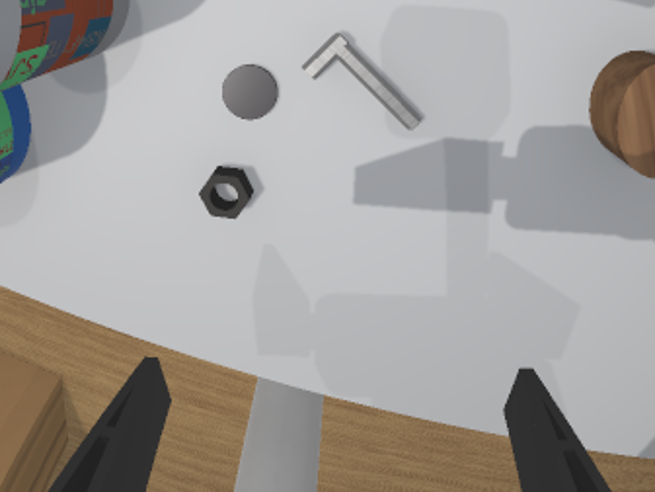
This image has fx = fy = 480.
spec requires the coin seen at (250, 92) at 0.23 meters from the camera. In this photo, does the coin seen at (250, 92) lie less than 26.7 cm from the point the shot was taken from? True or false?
True.
